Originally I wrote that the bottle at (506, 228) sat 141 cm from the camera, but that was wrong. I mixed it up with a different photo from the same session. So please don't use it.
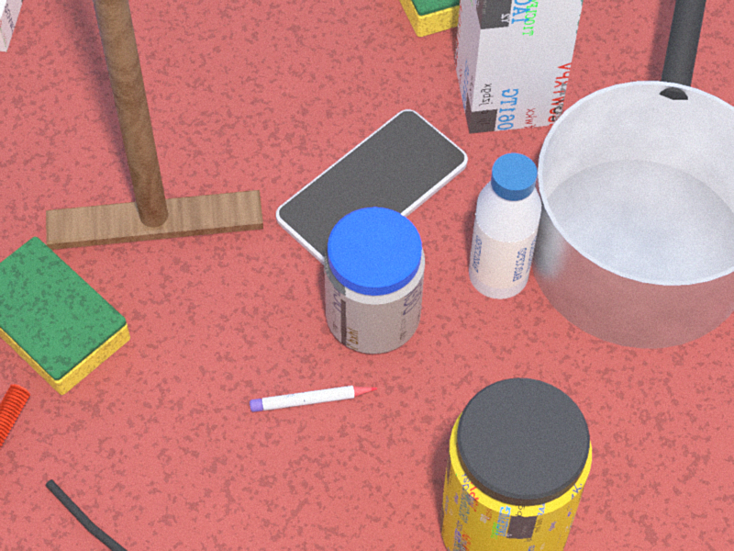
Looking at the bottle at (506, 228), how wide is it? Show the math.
Depth ≈ 107.9 cm
Edges: (474, 221), (537, 230)
Apparent span = √((537 - 474)² + (230 - 221)²) = 64 px
Focal length ≈ 1570 px
Actual span = depth × apparent span / focal length = 107.9 × 64 / 1570 = 4.4 cm
